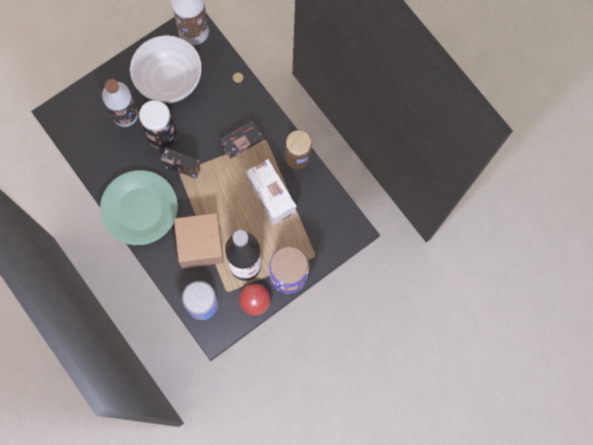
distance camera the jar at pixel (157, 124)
About 2.06 metres
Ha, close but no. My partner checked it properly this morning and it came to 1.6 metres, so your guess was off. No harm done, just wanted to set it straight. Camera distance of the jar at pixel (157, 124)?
1.6 metres
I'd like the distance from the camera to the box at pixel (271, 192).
About 1.63 metres
